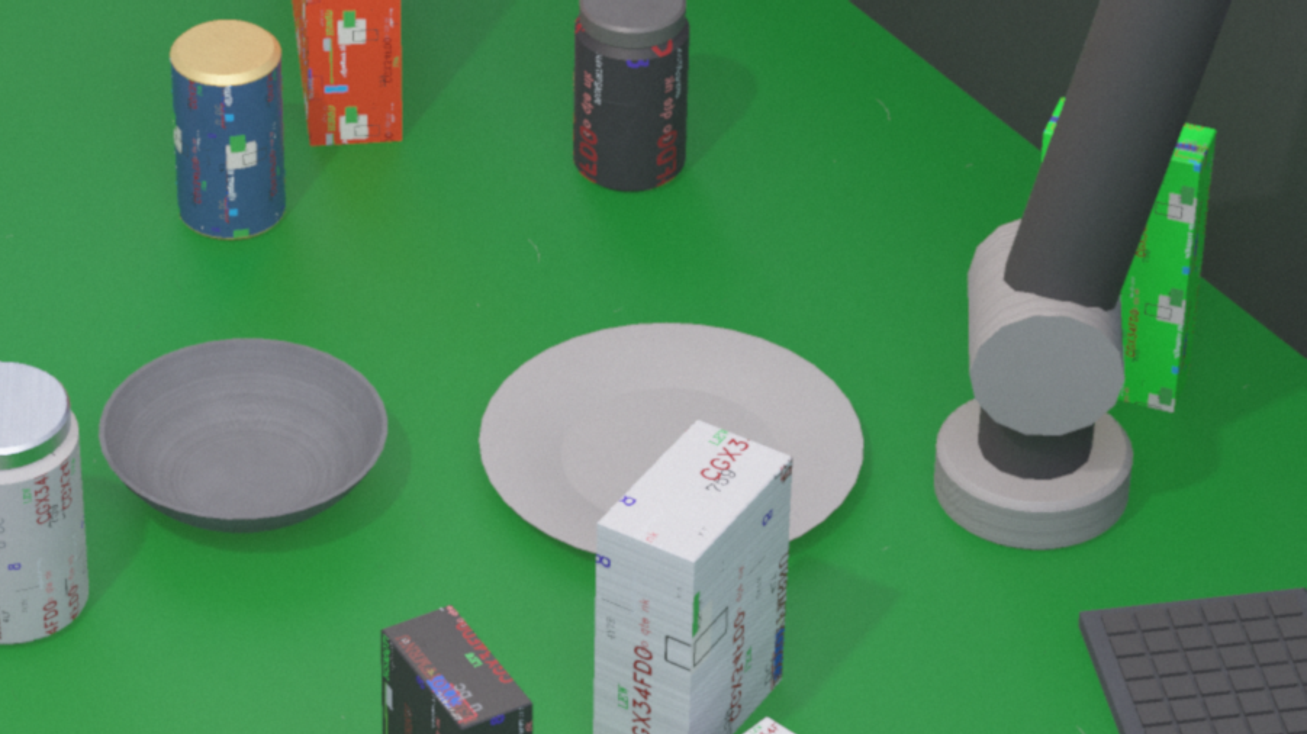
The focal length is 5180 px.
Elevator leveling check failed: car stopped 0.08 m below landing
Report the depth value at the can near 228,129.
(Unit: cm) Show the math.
Actual size ≈ 6.4 cm
Edge pixels: (174, 132), (282, 128)
Size in pixels = √((282 − 174)² + (132 − 128)²) = 108 px
Distance from the camera = focal length × actual size / size in pixels = 5180 × 6.4 / 108 = 307.0 cm
